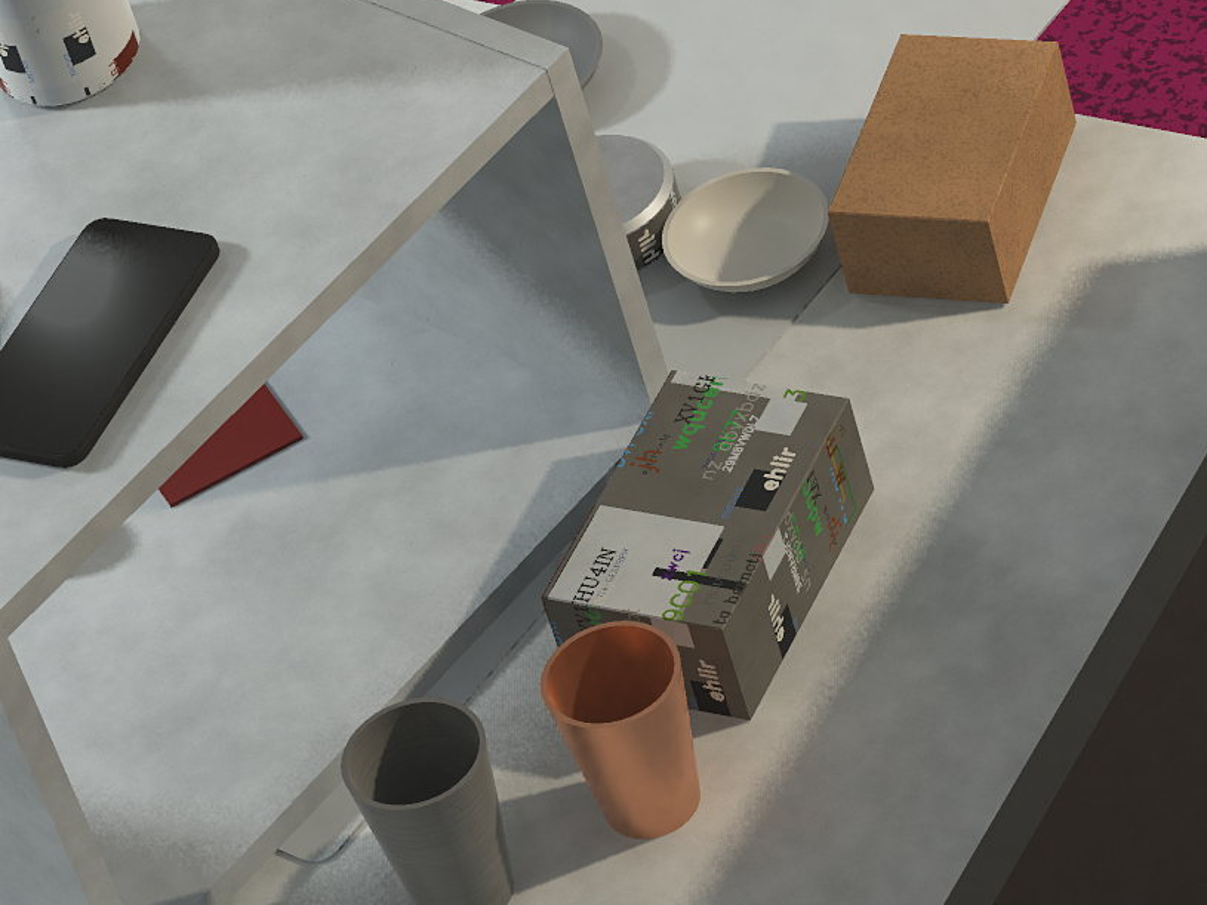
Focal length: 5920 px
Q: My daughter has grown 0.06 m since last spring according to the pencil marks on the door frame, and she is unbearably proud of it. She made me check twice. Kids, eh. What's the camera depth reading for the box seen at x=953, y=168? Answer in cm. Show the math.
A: True size: about 10.3 cm
Edges: (861, 132), (1046, 202)
Size in pixels = sqrt((1046 - 861)^2 + (202 - 132)^2) = 198 px
Depth = focal length * true size / size in pixels = 5920 * 10.3 / 198 = 308.0 cm
